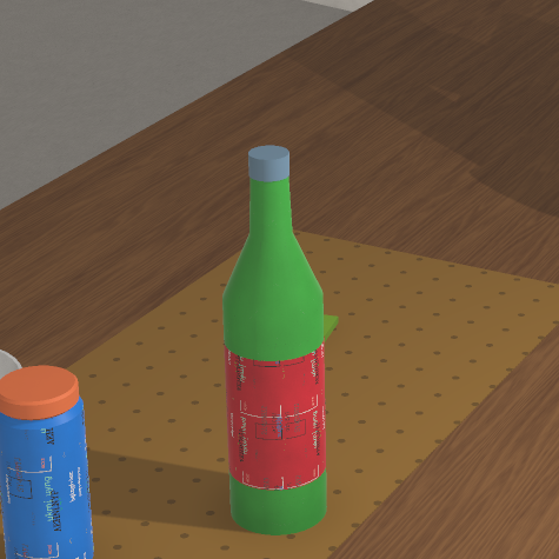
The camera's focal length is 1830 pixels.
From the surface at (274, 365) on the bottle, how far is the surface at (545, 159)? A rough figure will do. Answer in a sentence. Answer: The 3D distance between the surface at (274, 365) on the bottle and the surface at (545, 159) comes to 3 ft.
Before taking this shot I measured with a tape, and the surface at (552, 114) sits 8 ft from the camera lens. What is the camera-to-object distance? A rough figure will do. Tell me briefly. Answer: The surface at (552, 114) is at a depth of 8 ft.
